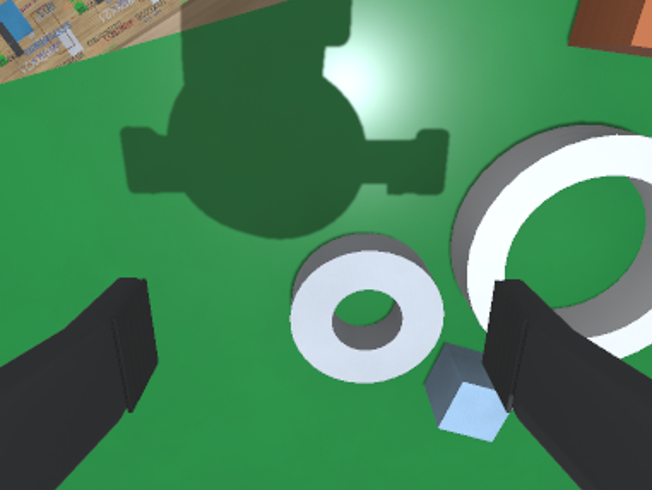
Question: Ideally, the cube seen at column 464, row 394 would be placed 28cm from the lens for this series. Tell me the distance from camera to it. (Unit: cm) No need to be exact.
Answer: approximately 21cm

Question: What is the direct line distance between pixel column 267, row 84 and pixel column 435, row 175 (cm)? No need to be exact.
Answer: approximately 8cm

